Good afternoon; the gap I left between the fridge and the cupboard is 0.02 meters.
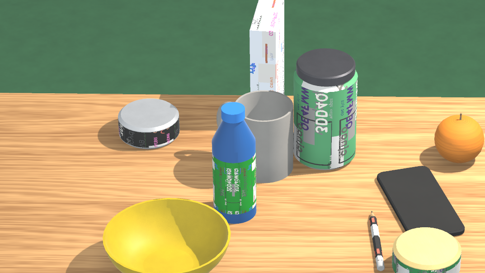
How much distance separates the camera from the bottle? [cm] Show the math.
Physical span ≈ 5.5 cm
Edges: (212, 163), (255, 162)
Span in pixels = √((255 - 212)² + (163 - 162)²) = 43 px
Focal length ≈ 1580 px
Depth = focal length × physical span / span in pixels = 1580 × 5.5 / 43 = 202.1 cm
